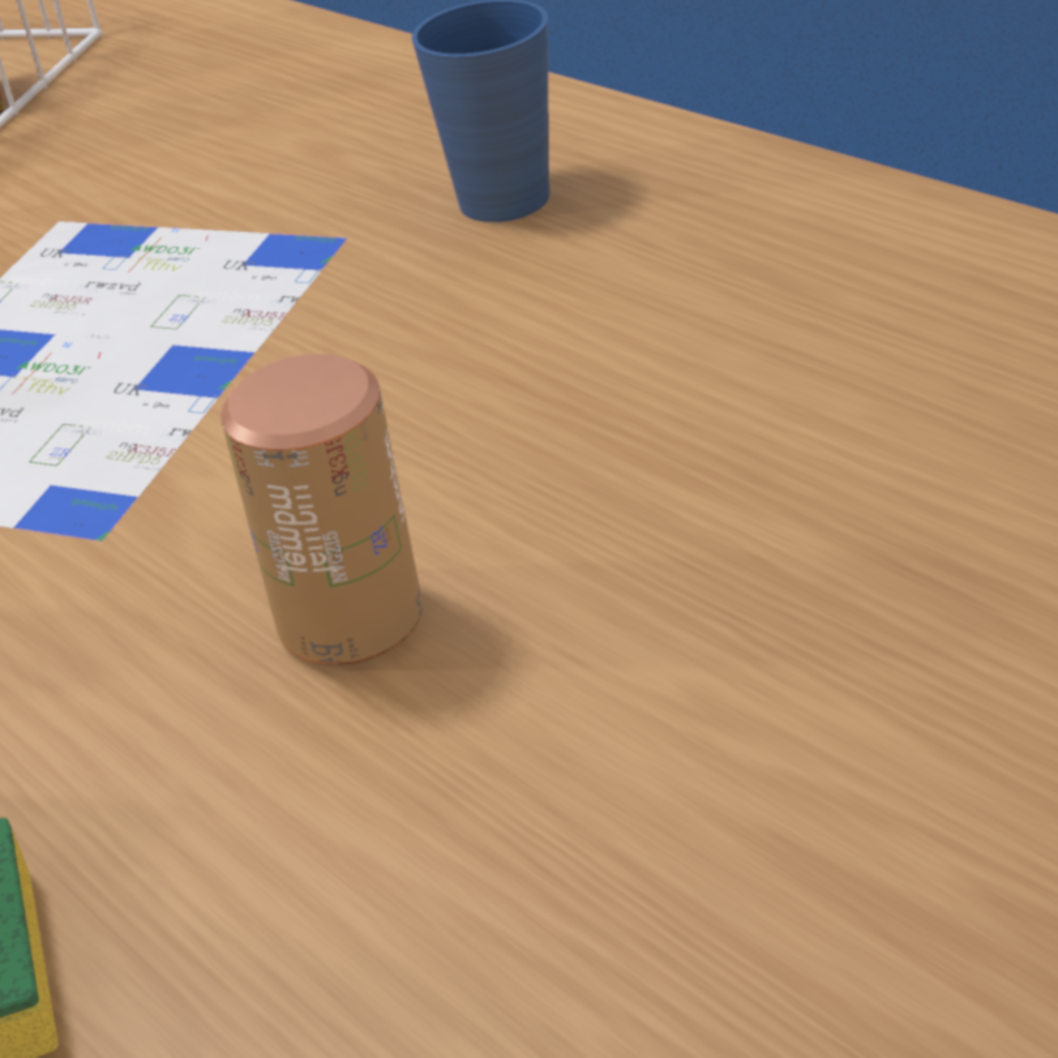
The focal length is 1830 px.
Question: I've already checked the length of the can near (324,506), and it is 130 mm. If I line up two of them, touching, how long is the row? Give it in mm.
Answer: 260

